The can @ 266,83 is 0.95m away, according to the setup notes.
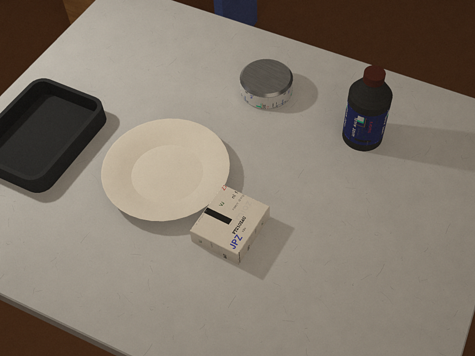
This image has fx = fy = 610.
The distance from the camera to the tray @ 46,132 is 0.92m.
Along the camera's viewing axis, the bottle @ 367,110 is 0.85m out.
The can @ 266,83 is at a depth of 0.95m.
